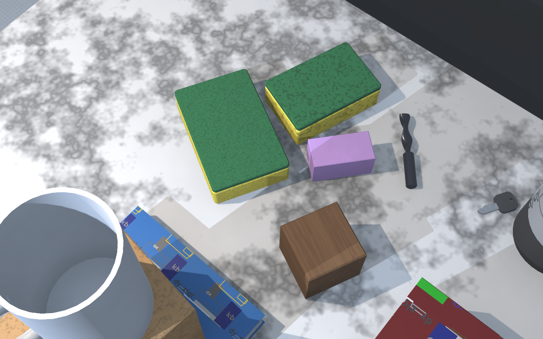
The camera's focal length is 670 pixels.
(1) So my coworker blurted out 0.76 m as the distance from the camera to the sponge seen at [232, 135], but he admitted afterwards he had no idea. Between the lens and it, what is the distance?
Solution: roughly 0.614 m
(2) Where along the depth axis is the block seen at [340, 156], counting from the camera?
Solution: roughly 0.606 m
